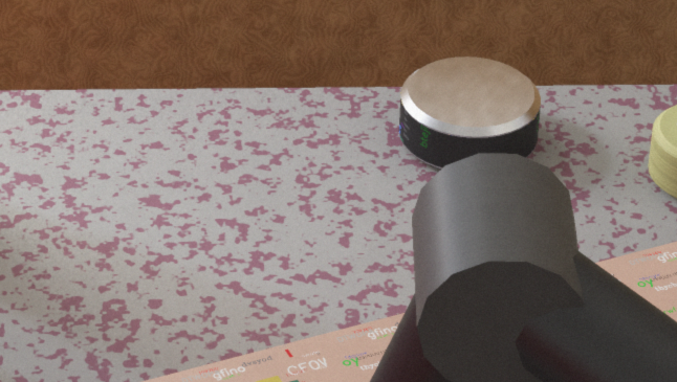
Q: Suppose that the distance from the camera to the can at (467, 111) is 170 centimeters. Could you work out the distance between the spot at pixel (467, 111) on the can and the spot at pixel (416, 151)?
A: 4.1 centimeters
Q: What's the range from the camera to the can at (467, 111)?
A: 170 centimeters
